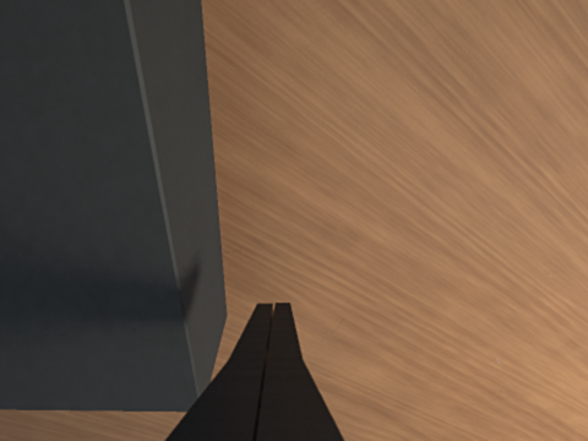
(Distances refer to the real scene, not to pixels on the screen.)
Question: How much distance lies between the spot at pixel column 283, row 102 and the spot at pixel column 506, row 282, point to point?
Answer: Approx. 170 mm

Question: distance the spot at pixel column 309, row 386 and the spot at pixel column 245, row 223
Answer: Approx. 102 mm

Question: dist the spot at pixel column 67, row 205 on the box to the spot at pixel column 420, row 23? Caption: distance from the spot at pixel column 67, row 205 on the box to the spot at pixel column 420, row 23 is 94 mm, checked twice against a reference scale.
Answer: 94 mm

